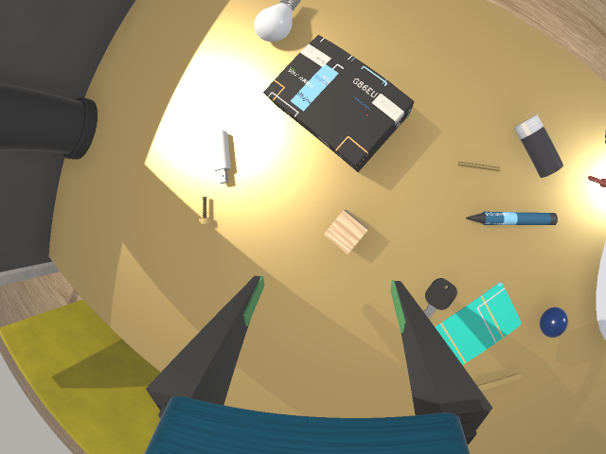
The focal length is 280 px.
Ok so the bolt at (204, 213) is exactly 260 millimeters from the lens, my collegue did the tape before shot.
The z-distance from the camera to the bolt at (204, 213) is 260 millimeters.
